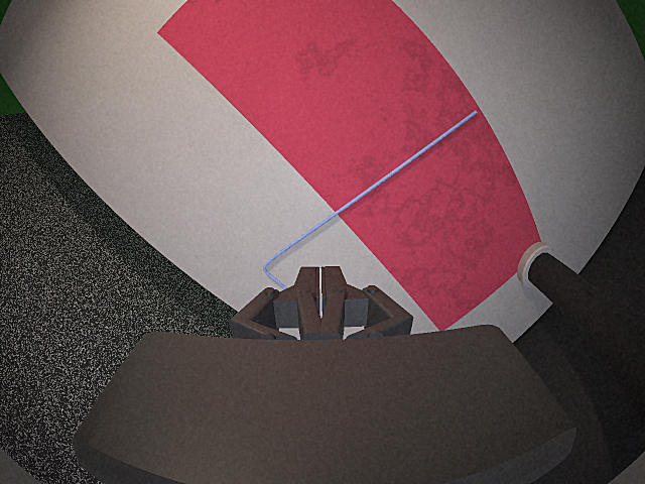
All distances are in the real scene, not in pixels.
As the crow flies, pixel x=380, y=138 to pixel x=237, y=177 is 19.6 cm.
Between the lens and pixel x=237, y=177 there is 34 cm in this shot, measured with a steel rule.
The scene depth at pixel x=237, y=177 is 34 cm.
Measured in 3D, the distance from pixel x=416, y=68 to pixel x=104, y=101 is 47.3 cm.
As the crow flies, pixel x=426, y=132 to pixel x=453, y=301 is 28.7 cm.
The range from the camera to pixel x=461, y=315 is 43.3 cm.
